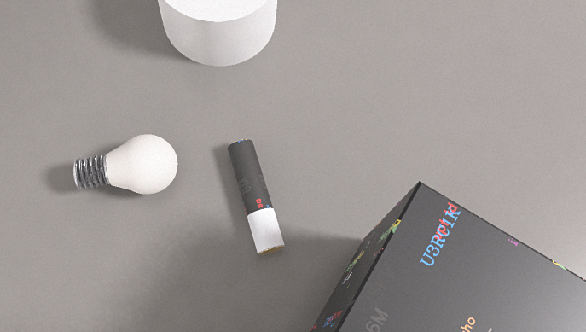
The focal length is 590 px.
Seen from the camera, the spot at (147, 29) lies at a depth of 254 mm.
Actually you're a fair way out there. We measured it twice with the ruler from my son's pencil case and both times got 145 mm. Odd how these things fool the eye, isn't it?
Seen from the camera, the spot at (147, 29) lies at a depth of 145 mm.
